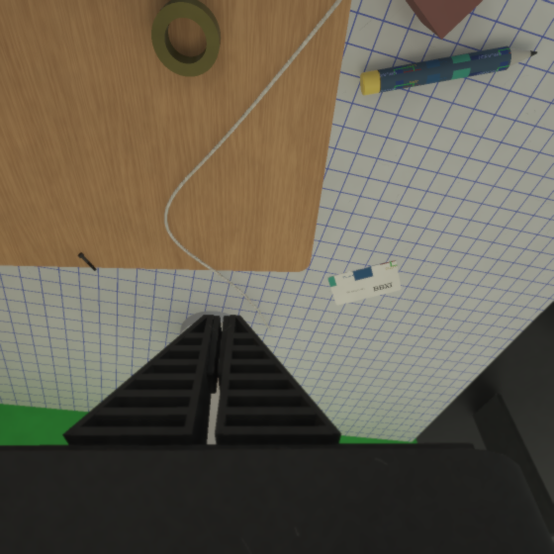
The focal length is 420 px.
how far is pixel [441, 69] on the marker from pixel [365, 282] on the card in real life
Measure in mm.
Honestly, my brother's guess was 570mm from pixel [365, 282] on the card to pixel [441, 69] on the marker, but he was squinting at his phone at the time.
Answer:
~259mm
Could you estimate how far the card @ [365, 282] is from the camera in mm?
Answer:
Maybe 535mm.
